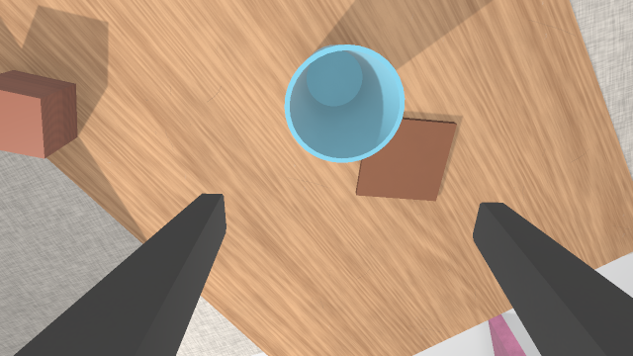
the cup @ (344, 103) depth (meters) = 0.305
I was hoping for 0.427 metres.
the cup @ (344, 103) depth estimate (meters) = 0.305
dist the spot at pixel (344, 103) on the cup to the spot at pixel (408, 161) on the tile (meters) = 0.076
